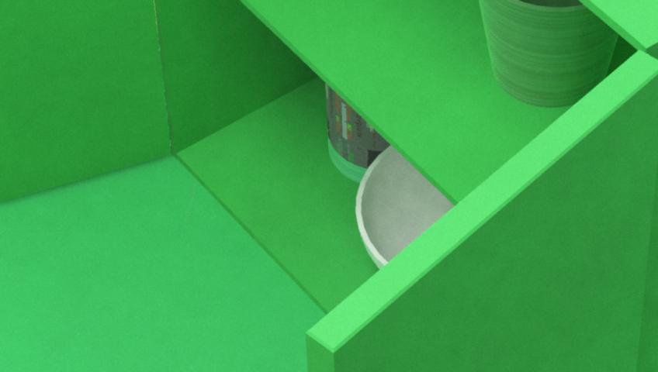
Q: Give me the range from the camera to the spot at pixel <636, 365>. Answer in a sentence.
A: In camera coordinates, the spot at pixel <636, 365> has a depth of 1123 millimetres.
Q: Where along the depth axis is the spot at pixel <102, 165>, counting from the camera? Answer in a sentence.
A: The distance from the camera to the spot at pixel <102, 165> is 1485 millimetres.
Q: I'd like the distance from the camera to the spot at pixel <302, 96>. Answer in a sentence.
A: The z-distance from the camera to the spot at pixel <302, 96> is 1526 millimetres.
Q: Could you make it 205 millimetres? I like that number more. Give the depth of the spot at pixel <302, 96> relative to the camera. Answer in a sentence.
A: Measured from the camera, the spot at pixel <302, 96> is 1526 millimetres away.
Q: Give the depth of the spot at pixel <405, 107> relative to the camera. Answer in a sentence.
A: The camera is separated from the spot at pixel <405, 107> by 1242 millimetres.
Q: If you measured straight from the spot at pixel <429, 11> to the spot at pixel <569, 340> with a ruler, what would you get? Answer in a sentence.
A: From the spot at pixel <429, 11> to the spot at pixel <569, 340> it is 292 millimetres.
